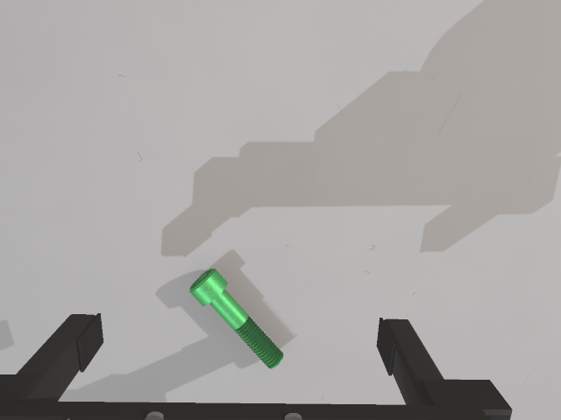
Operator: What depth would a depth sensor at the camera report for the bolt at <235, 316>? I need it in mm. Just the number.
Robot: 184
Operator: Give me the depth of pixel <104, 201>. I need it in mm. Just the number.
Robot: 184
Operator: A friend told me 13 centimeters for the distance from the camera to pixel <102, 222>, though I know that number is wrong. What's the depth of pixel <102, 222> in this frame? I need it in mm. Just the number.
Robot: 185
